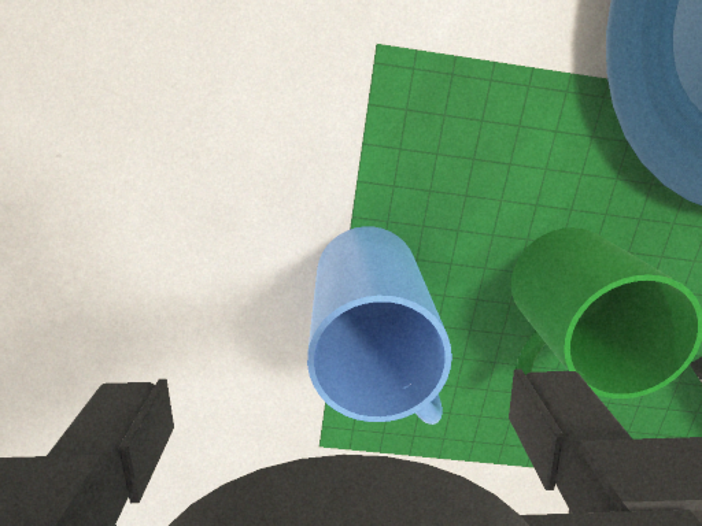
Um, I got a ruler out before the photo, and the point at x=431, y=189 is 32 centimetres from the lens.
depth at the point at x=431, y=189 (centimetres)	32
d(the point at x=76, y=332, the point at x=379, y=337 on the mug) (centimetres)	20.8
